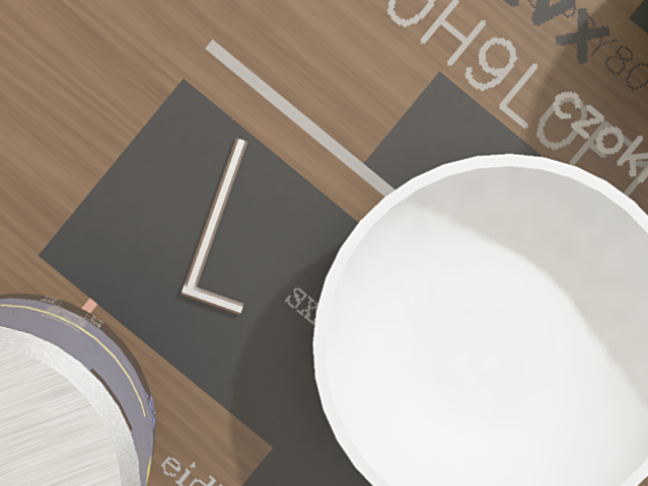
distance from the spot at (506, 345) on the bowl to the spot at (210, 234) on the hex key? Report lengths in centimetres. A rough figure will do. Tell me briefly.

Estimated: 9 centimeters.

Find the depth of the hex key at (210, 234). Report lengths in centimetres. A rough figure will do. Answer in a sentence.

It's 54 centimeters away.

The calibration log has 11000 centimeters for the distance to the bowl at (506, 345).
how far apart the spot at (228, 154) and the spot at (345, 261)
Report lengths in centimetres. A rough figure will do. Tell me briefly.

Roughly 5 centimeters.

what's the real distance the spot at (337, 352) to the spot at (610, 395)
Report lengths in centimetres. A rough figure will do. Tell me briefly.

~8 centimeters

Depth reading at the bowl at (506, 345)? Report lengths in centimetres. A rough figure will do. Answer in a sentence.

That 11000 centimeters doesn't fit this picture. I'd estimate 54 centimeters.

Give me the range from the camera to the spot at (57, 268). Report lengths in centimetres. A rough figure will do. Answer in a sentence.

It's about 54 centimeters away.

